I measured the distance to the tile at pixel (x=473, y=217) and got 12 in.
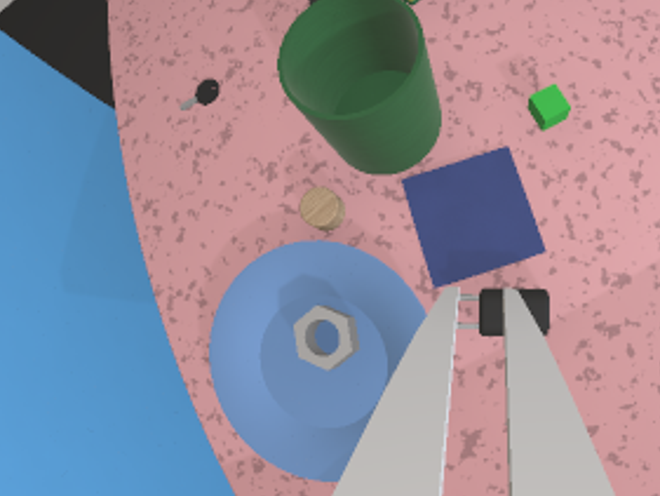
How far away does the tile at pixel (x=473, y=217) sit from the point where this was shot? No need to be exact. 12 in
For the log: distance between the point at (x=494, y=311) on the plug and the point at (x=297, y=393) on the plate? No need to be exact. 6 in
